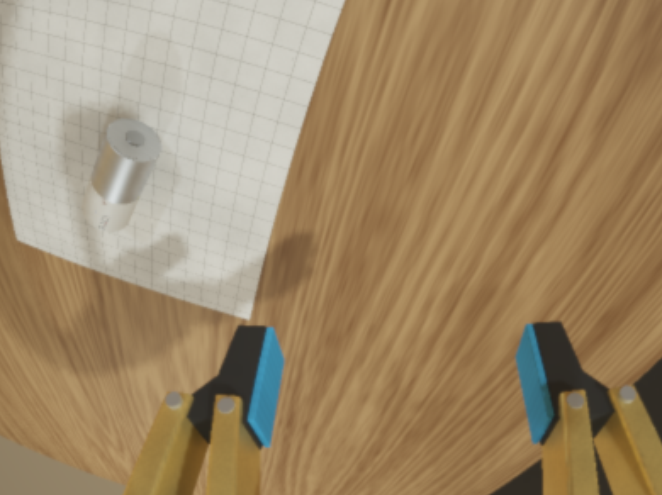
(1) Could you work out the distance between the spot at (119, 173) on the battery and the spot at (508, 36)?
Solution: 21 centimetres
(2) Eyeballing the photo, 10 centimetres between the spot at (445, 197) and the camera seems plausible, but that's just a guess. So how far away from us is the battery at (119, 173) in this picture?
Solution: 22 centimetres
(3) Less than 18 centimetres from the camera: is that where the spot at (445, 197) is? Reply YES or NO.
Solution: NO
